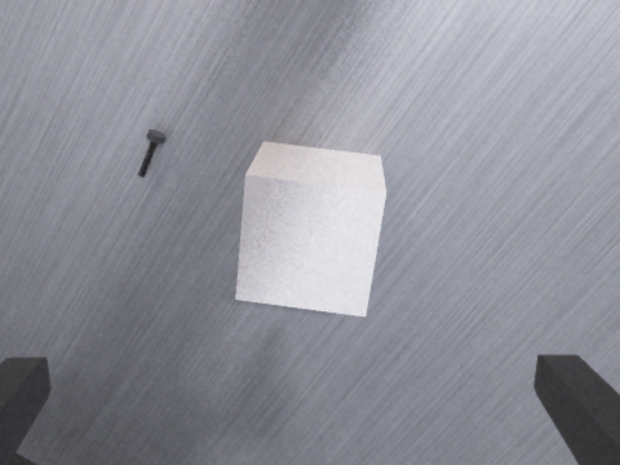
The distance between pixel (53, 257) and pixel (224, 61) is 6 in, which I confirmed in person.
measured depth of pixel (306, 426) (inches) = 15.7
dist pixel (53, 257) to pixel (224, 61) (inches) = 6
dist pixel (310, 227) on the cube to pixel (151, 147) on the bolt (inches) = 4.1
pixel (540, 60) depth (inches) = 12.3
